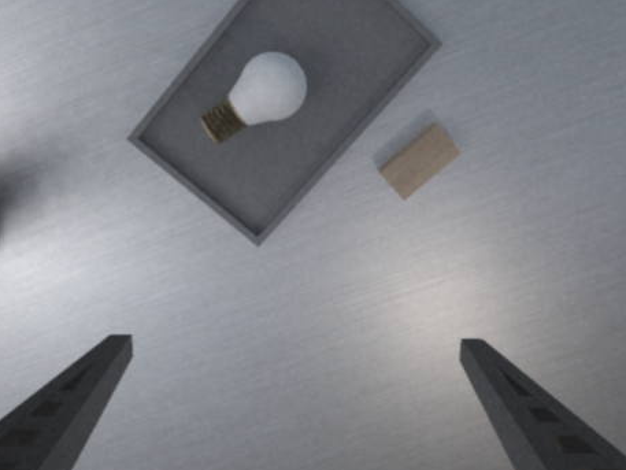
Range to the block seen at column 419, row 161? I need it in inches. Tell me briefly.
17.1 in or so.

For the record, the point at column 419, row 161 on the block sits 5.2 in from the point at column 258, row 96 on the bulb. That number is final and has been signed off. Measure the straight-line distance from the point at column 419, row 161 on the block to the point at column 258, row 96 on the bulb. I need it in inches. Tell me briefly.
It comes to 5.2 in.

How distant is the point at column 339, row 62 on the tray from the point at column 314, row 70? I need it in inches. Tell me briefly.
Straight line: 0.8 in.

